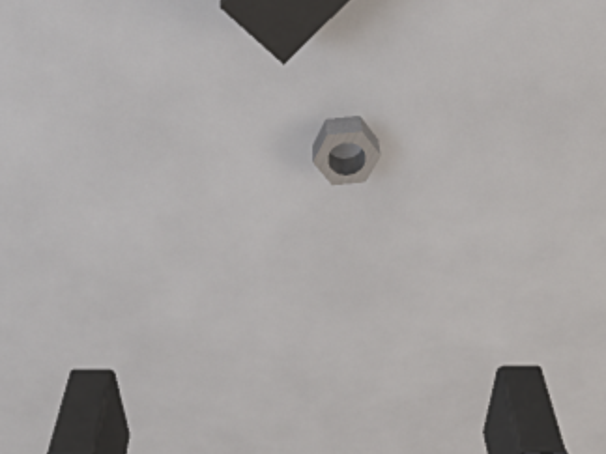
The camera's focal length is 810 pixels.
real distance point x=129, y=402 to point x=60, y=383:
41 mm.
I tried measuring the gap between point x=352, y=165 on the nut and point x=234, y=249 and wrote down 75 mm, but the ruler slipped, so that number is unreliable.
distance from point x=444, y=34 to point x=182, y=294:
183 mm.
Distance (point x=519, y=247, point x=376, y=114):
106 mm.
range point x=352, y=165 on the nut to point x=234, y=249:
77 mm.
